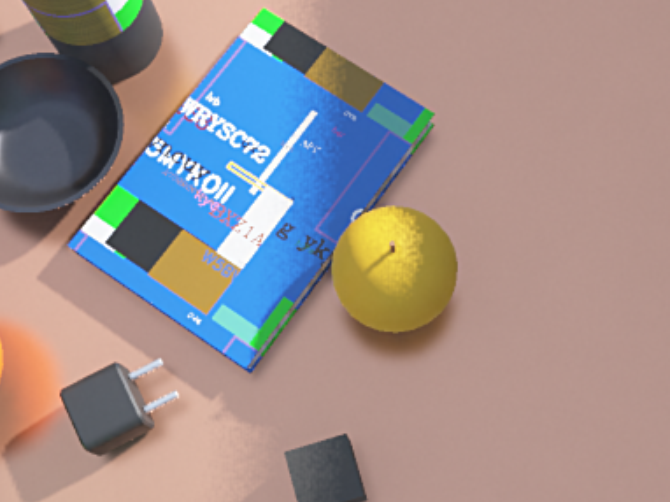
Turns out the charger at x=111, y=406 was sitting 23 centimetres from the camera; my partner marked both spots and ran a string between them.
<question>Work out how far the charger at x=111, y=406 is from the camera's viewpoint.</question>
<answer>23 centimetres</answer>
